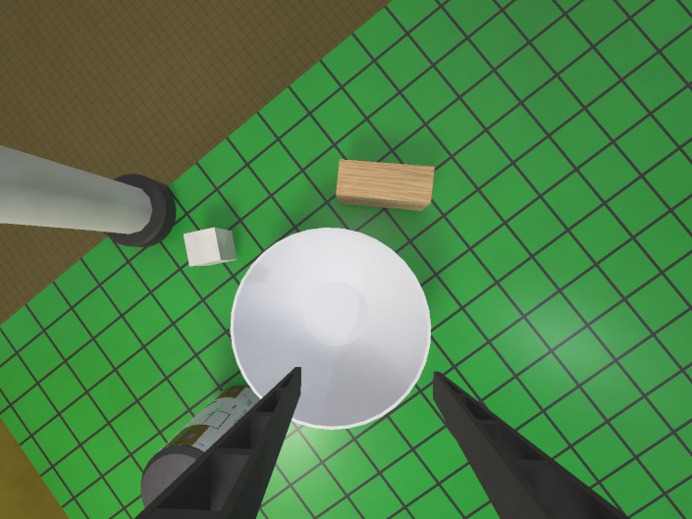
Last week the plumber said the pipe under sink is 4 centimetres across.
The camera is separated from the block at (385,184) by 26.6 centimetres.
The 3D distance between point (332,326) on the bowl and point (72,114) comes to 144.6 centimetres.
